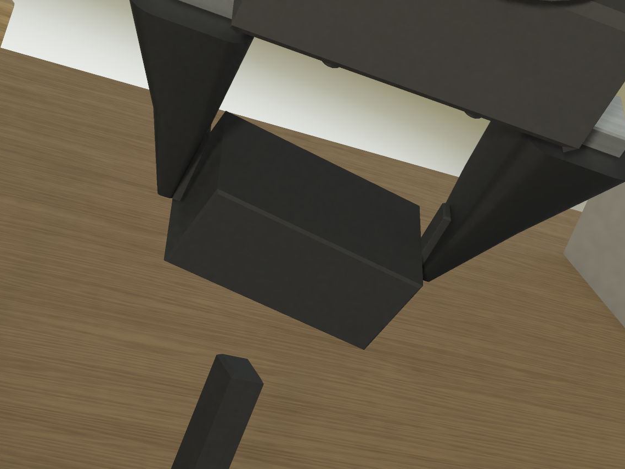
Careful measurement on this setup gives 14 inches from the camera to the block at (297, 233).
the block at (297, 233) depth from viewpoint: 14 inches
